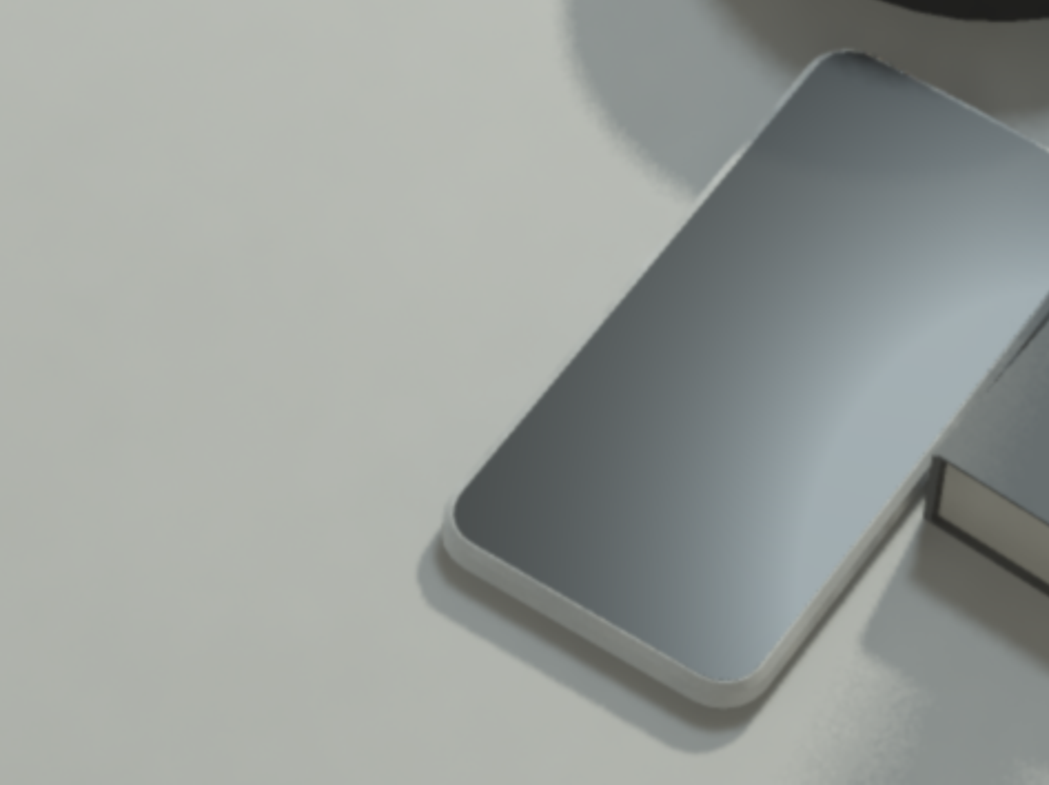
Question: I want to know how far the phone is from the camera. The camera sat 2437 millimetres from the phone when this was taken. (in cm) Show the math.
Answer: Depth = 243.7 cm (your figure)
So the depth is 243.7 cm.
